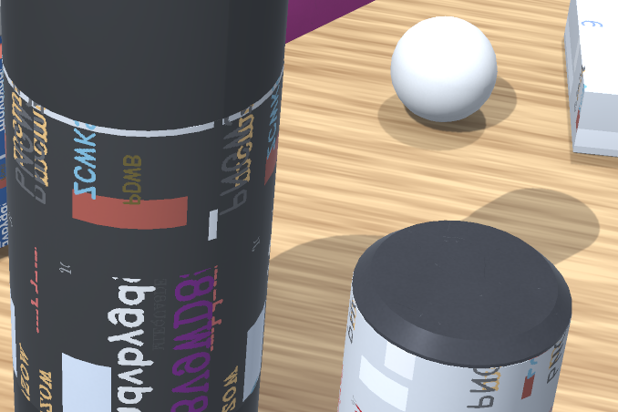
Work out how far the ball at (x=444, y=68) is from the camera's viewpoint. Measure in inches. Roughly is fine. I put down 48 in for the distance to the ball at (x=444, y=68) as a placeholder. 27 in
